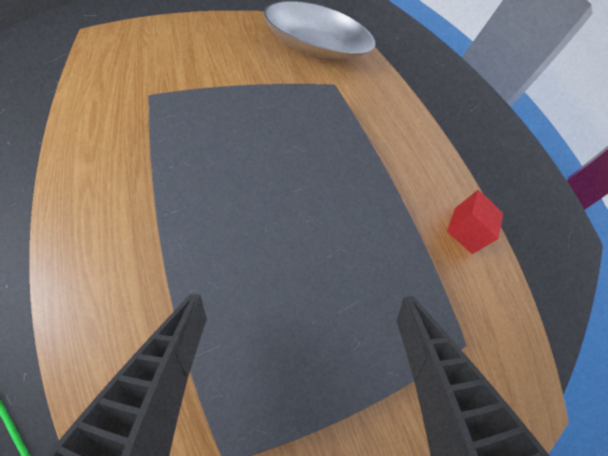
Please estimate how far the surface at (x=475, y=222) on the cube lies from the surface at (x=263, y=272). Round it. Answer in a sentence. Going straight from the surface at (x=475, y=222) on the cube to the surface at (x=263, y=272) covers 7 inches.
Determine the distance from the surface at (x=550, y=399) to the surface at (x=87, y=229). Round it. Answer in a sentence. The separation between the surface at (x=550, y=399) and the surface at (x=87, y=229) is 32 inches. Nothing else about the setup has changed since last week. Measured point to point, the surface at (x=550, y=399) and the surface at (x=87, y=229) are 32 inches apart.
